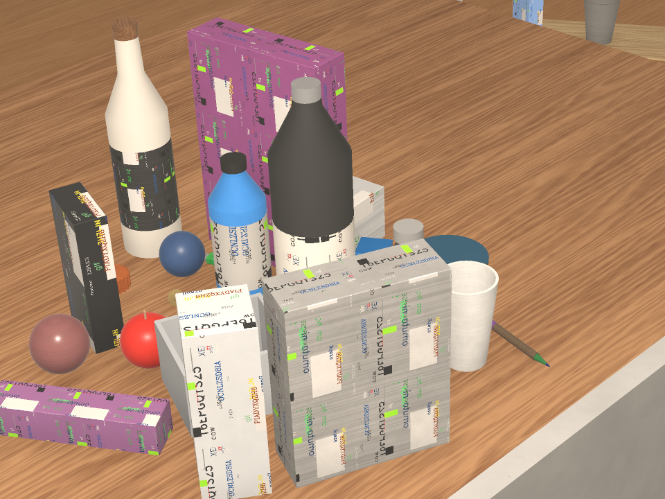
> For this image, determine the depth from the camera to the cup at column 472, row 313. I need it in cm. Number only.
131.8
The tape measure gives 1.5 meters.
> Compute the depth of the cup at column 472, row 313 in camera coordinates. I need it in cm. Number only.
150
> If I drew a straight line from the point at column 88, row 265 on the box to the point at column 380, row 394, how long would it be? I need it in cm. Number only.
41.9
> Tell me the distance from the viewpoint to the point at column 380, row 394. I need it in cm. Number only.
136.9
